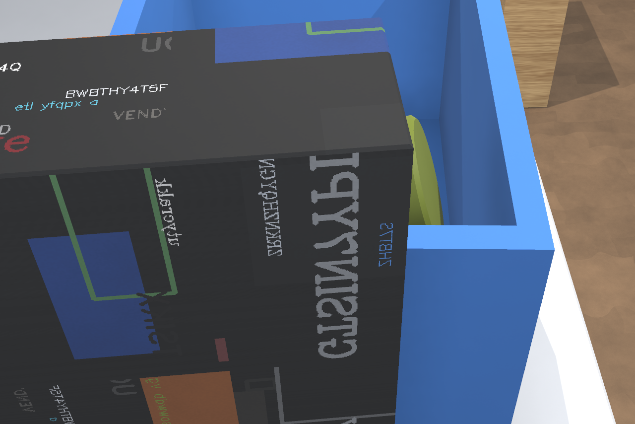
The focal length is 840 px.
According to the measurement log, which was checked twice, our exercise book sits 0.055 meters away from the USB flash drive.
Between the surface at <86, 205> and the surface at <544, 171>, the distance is 1.634 meters.
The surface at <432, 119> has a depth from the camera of 0.637 meters.
